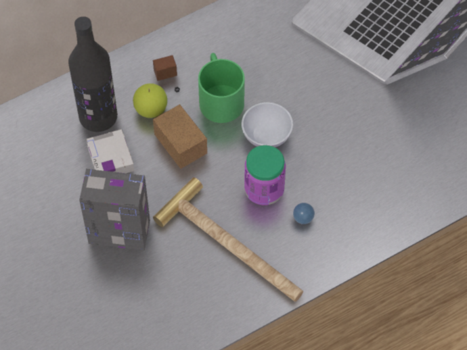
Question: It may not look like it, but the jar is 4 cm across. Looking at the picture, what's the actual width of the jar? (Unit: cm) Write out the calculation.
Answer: Physical span = 4.0 cm, as given
So the width is 4.0 cm.
